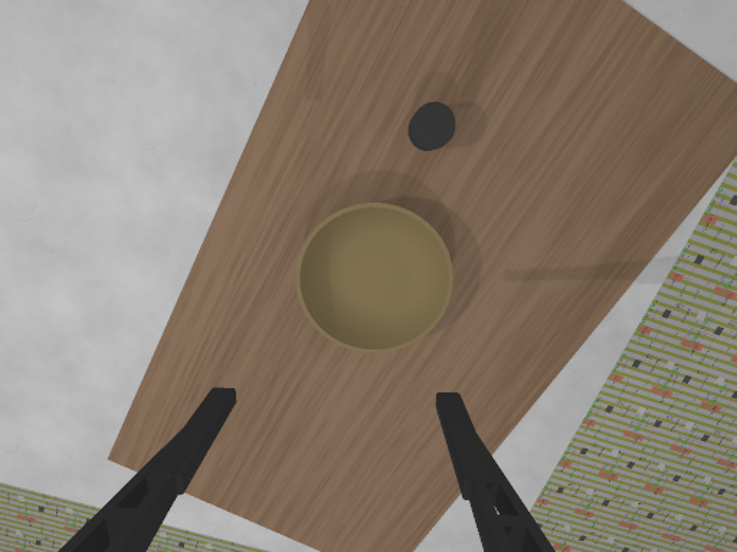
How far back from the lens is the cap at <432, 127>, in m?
0.23 m
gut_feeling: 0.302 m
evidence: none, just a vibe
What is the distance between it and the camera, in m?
0.23 m
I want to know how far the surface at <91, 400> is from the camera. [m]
0.326 m
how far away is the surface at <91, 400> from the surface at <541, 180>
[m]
0.418 m
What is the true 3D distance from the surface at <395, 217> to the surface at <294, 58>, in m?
0.126 m
